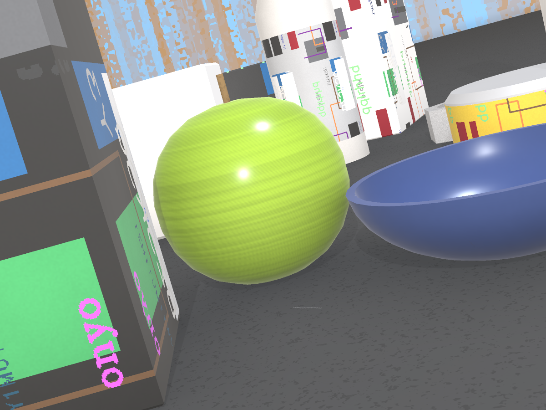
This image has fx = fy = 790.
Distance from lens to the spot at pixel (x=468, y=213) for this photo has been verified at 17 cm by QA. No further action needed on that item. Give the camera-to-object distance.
17 cm
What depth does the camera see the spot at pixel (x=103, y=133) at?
17.8 cm
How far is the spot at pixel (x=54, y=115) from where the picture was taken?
14.9 cm
